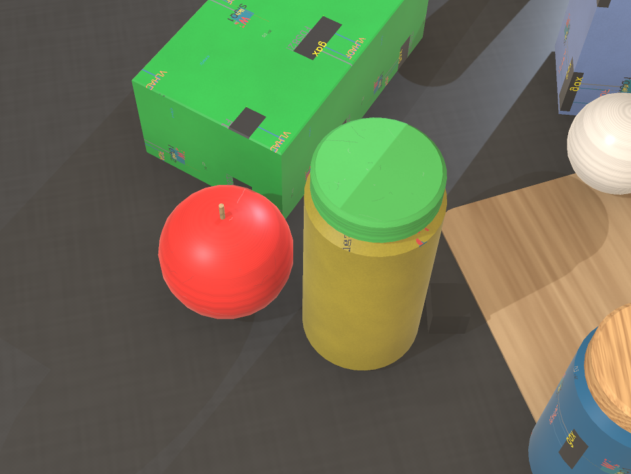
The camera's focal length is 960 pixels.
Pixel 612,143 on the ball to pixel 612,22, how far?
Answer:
2.6in
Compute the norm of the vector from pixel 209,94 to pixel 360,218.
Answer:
6.4in
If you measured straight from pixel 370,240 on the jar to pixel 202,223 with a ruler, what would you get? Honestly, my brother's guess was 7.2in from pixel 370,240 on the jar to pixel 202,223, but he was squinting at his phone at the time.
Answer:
4.3in
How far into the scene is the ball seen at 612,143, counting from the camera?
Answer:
20.2in
